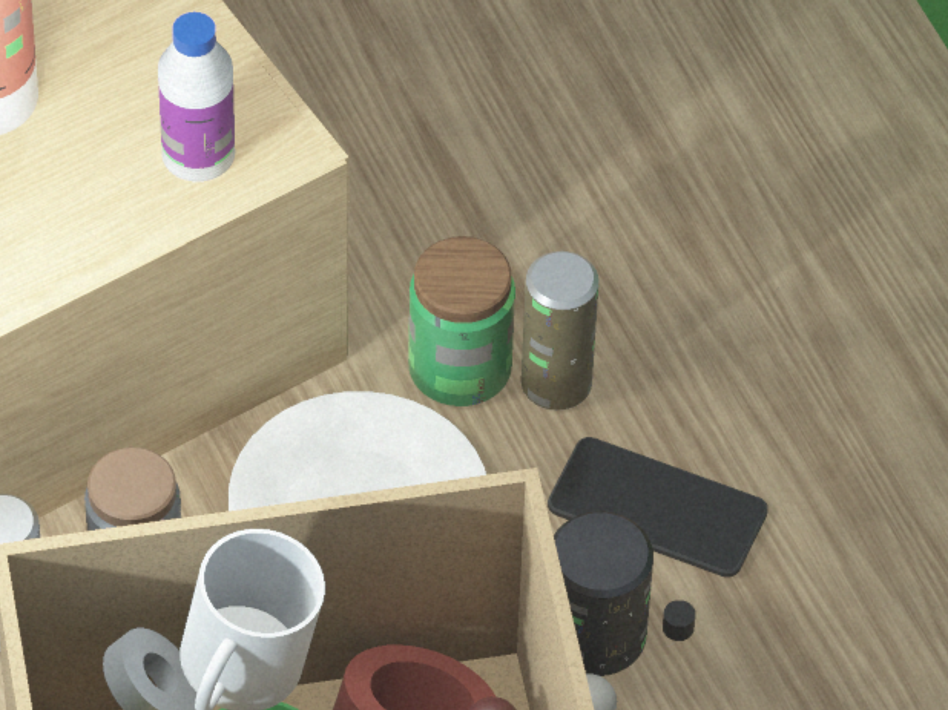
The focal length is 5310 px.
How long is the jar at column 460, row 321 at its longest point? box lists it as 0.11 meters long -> You said it's 0.11 meters.
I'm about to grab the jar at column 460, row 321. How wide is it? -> 0.06 meters
